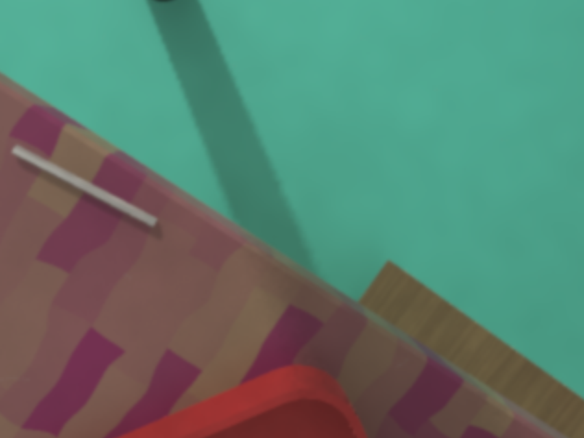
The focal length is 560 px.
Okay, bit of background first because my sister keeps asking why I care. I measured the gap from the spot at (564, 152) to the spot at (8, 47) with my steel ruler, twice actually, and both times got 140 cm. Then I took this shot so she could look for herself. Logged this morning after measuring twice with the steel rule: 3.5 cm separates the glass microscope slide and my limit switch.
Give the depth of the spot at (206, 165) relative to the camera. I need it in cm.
139.1 centimetres.
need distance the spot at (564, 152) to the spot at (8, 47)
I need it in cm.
140 centimetres.
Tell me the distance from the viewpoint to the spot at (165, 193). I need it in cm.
24.7 centimetres.
